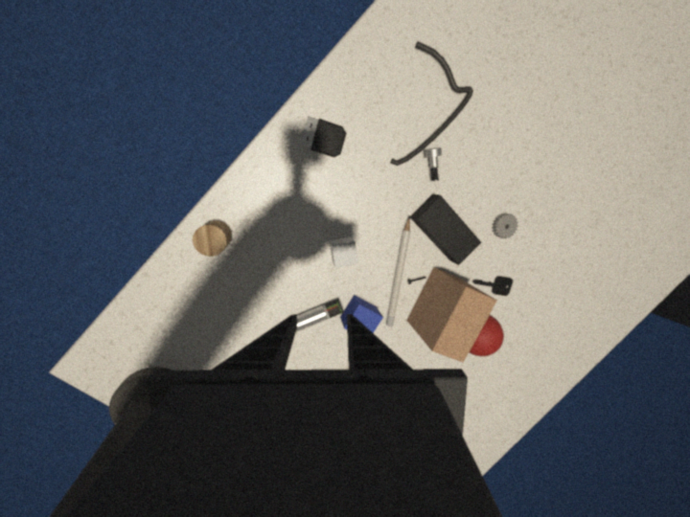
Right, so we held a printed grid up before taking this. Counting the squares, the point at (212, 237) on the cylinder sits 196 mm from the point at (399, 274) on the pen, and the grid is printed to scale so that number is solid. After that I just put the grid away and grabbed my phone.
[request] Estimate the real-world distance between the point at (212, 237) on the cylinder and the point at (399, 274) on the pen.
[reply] 196 mm
